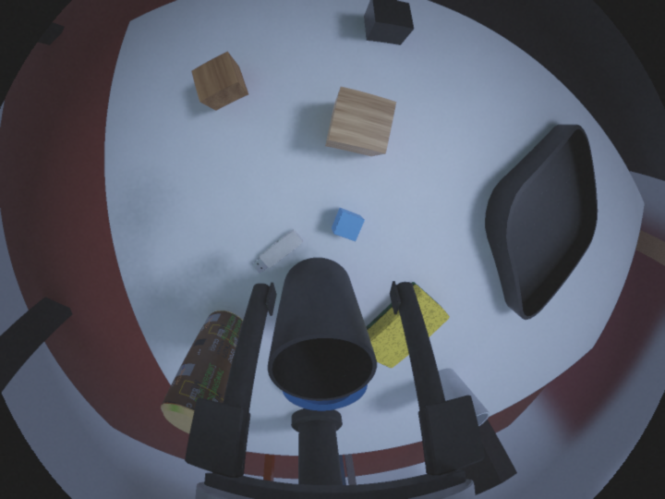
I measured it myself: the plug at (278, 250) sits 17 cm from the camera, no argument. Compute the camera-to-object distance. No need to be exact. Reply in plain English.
17 cm.
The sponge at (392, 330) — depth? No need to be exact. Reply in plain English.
19 cm from the camera.
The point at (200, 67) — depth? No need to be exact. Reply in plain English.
10 cm from the camera.
